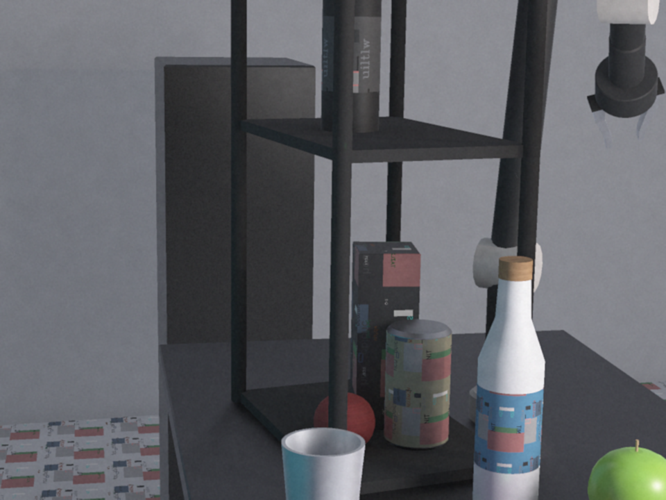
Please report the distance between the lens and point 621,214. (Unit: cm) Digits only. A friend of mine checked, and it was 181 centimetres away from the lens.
181
